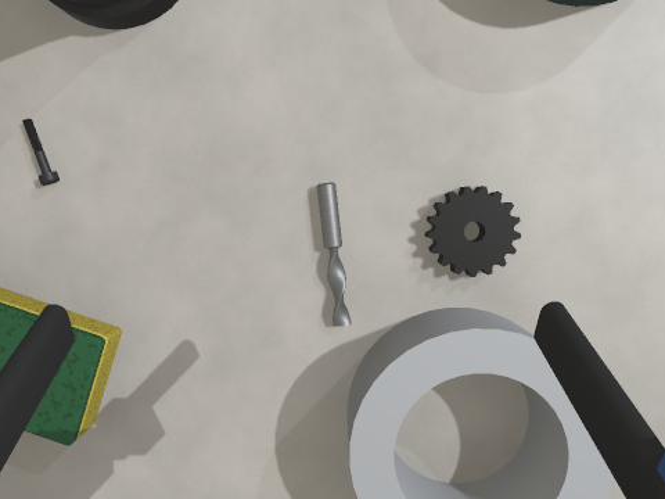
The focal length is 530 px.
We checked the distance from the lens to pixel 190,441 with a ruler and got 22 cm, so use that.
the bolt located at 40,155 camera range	21 cm
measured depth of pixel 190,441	22 cm
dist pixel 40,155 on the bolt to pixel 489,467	22 cm
